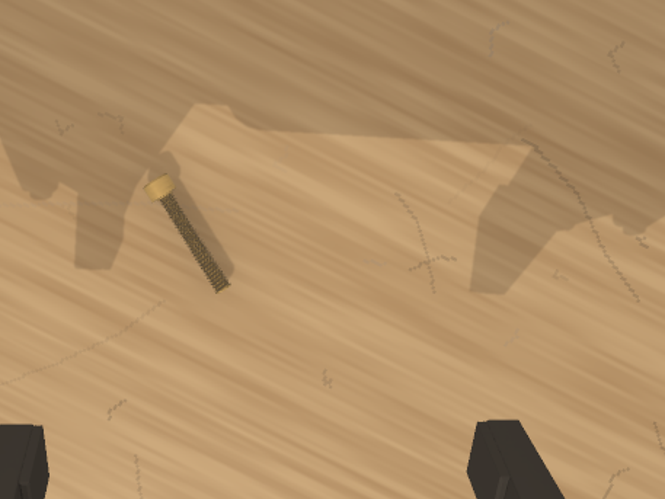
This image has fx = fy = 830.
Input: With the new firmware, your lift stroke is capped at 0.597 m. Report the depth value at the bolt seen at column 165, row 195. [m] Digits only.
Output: 0.171
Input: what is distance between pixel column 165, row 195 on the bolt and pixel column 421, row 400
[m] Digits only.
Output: 0.072
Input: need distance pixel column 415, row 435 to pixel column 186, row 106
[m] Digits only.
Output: 0.087
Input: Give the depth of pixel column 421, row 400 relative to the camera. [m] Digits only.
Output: 0.186
